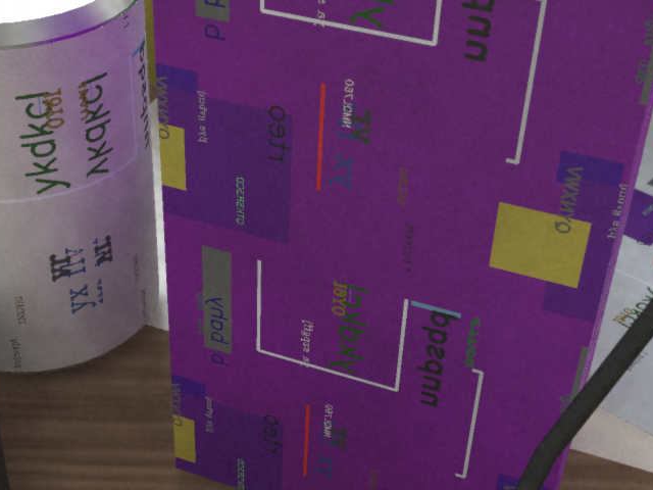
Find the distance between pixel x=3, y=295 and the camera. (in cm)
29.9 centimetres.
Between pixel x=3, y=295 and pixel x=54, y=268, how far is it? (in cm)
1.6 centimetres.
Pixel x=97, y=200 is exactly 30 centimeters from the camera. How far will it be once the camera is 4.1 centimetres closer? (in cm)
25.9 centimetres.
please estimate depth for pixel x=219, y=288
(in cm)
25.8 centimetres.
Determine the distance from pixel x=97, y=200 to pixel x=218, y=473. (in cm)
8 centimetres.
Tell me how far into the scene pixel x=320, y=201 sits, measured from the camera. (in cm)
23.4 centimetres.
